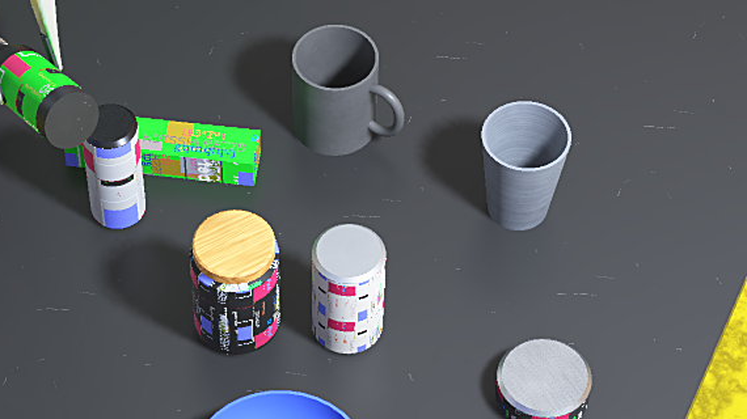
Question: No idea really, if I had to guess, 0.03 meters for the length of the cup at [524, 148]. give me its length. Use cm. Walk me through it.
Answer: Distance ≈ 215.5 cm
Opposite edges: (526, 101), (526, 228)
Span in pixels = 228 - 101 = 127 px
Focal length ≈ 2280 px
Real span = distance · span in pixels / focal length = 215.5 · 127 / 2280 = 12.0 cm
